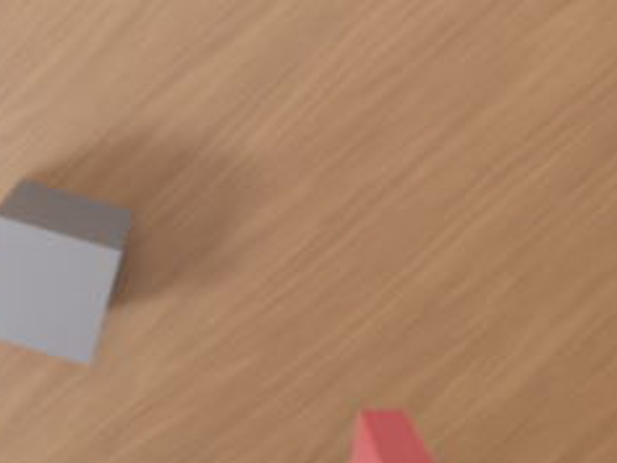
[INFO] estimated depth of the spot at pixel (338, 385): 37.5 centimetres
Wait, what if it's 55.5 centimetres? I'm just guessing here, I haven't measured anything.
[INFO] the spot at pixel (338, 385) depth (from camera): 37.5 centimetres
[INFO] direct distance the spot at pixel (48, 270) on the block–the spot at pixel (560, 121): 22.5 centimetres
